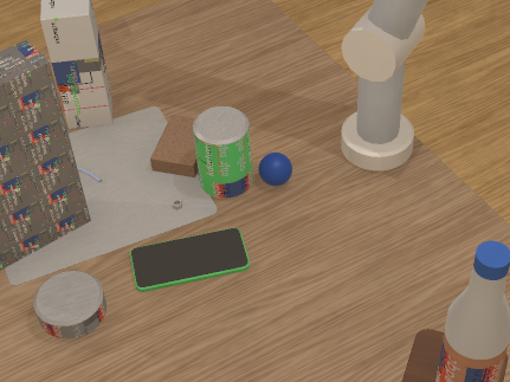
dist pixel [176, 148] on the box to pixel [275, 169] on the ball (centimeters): 15
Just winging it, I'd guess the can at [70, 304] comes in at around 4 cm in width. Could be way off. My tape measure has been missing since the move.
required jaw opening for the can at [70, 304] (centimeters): 8
